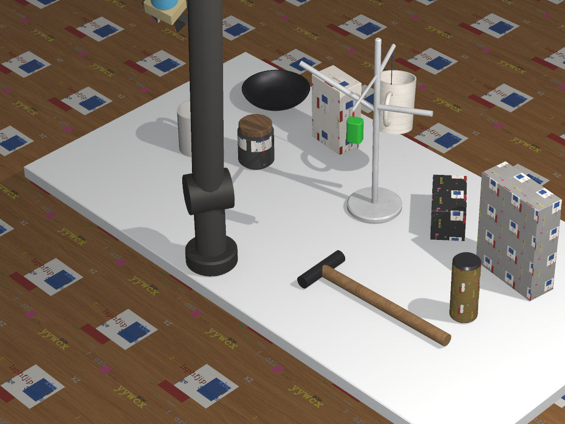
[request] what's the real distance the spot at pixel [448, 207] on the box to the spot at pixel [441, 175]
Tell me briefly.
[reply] Straight line: 0.11 metres.
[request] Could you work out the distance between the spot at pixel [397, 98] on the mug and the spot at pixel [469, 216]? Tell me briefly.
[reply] Straight line: 0.28 metres.
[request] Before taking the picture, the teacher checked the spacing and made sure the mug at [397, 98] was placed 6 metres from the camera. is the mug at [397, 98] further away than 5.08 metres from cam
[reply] Yes.
